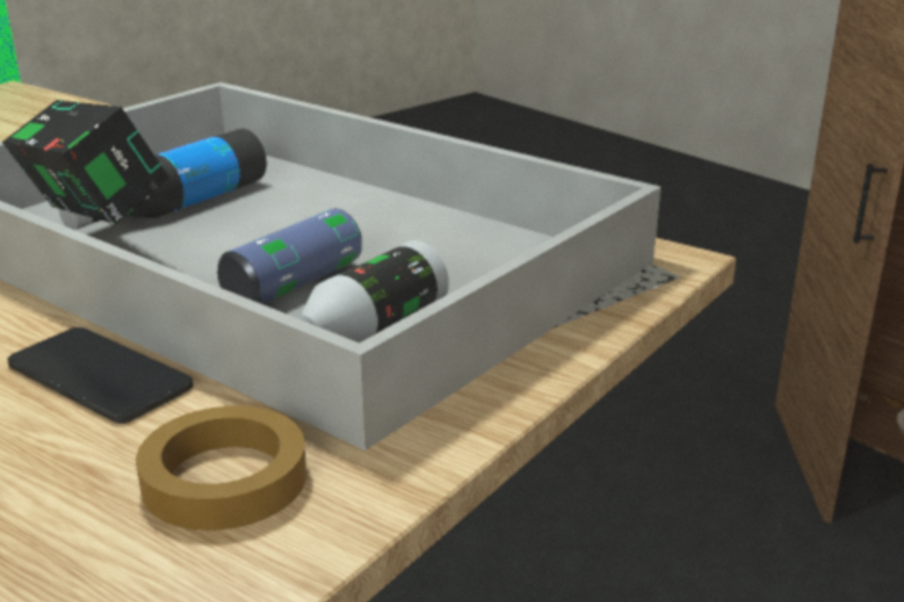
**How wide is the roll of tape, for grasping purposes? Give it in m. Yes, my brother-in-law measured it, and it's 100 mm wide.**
0.1 m.

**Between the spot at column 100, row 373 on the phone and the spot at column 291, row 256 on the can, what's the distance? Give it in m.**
0.188 m.

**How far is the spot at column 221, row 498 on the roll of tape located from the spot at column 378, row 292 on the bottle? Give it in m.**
0.239 m.

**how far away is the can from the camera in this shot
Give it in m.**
0.9 m.

